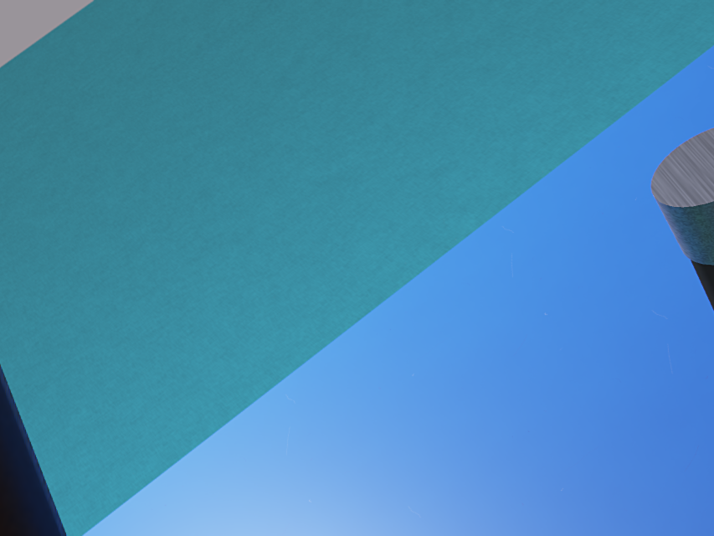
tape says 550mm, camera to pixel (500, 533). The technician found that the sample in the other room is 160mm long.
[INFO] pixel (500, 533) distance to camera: 550mm
